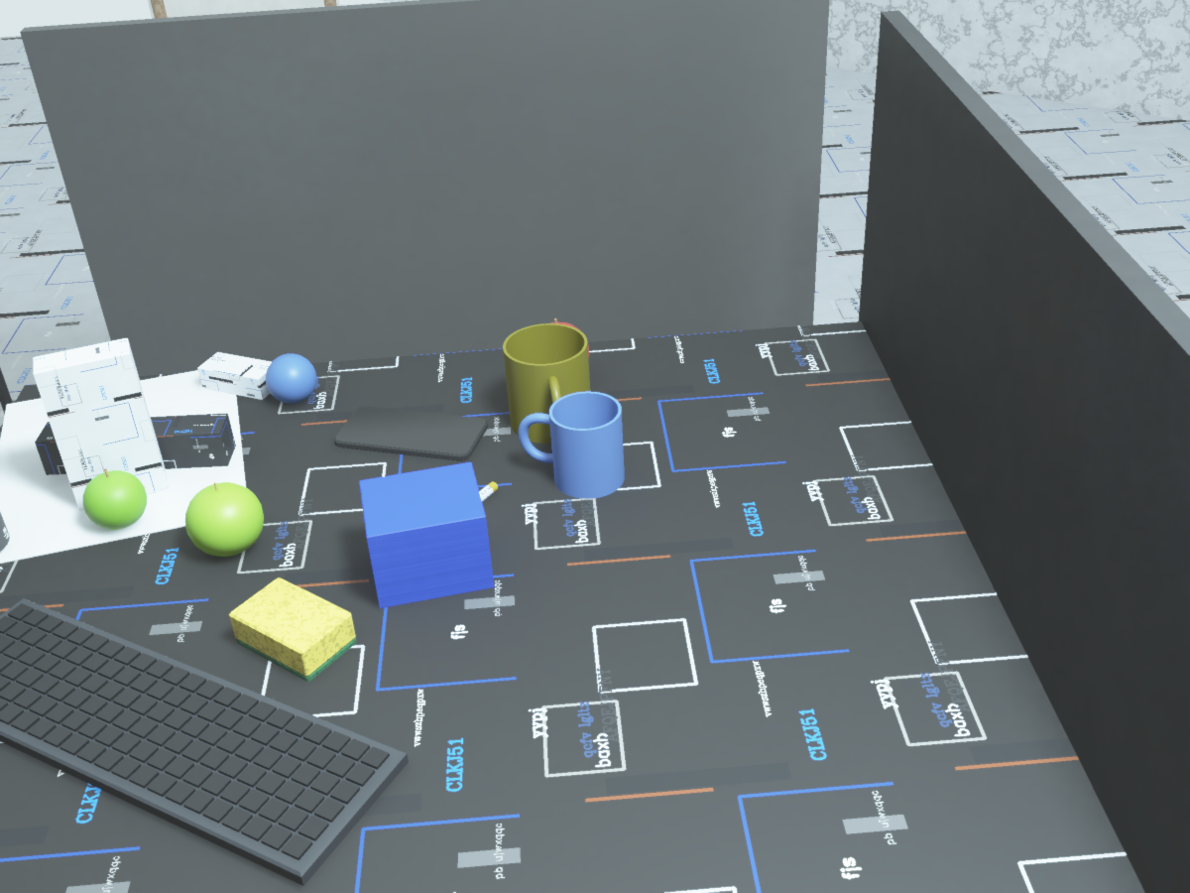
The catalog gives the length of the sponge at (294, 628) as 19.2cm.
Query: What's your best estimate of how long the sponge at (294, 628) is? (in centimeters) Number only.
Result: 19.2
